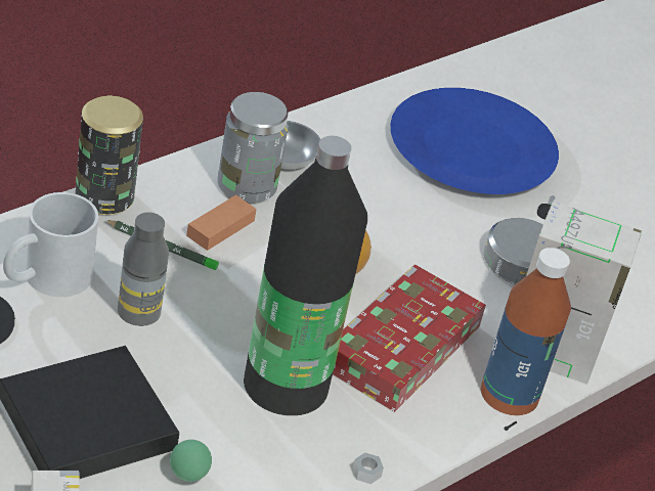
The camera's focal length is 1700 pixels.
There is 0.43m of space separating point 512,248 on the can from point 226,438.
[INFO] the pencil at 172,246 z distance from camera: 1.86m.
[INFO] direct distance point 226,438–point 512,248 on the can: 0.43m.
